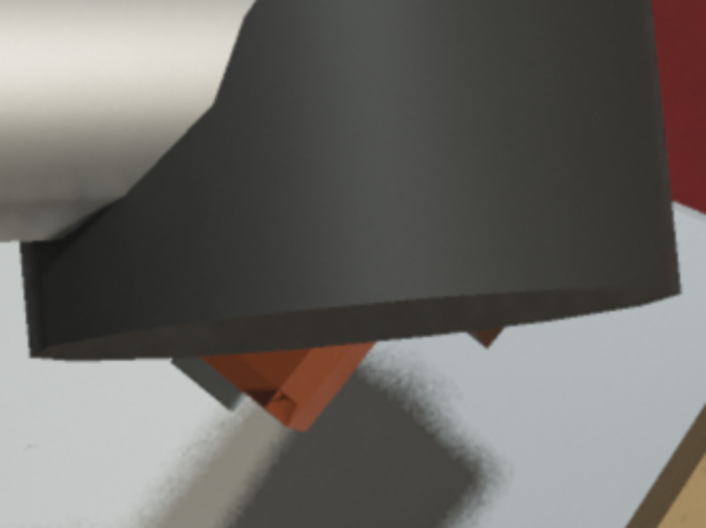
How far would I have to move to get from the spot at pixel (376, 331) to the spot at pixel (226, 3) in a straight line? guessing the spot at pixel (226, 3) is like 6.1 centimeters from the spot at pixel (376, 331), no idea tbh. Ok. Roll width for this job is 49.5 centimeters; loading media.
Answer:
about 7.4 centimeters
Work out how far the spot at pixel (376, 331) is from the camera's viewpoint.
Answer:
about 54.8 centimeters
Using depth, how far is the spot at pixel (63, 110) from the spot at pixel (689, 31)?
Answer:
about 128.7 centimeters
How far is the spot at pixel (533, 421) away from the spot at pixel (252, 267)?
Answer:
about 45.7 centimeters
